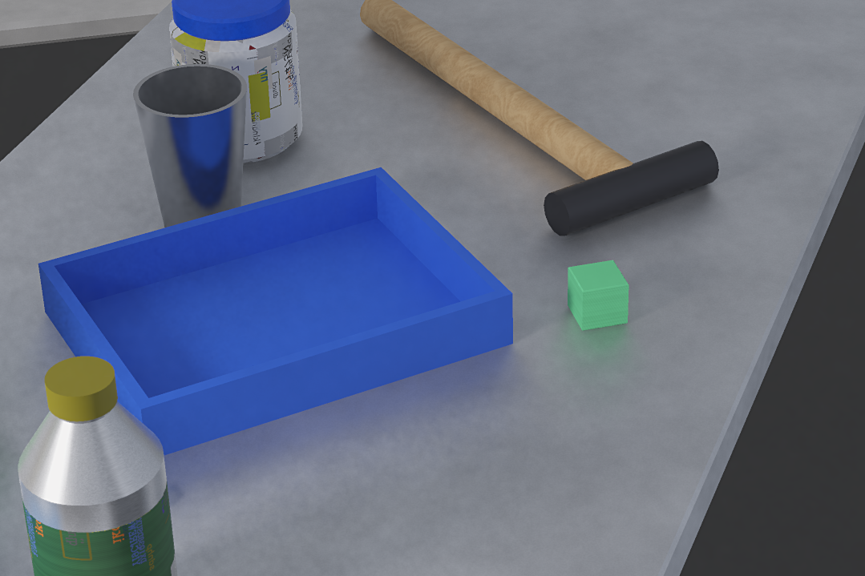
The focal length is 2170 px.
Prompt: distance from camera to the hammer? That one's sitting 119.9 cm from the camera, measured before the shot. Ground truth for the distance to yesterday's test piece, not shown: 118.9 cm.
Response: It's 119.9 cm, as stated.

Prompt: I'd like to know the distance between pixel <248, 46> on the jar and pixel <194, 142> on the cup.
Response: 9 cm

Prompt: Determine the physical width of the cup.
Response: 5.2 cm

